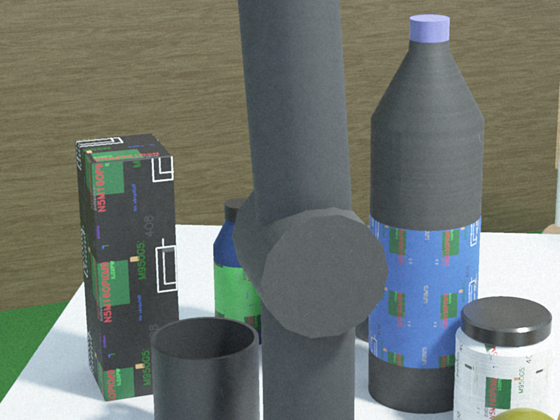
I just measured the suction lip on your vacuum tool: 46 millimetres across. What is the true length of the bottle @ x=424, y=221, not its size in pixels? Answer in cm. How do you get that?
Distance from the camera ≈ 105.6 cm
Endpoints: (424, 413), (428, 14)
Apparent size = sqrt((428 - 424)^2 + (413 - 14)^2) = 399 px
Focal length ≈ 1350 px
Physical size = distance from the camera * apparent size / focal length = 105.6 * 399 / 1350 = 31.2 cm
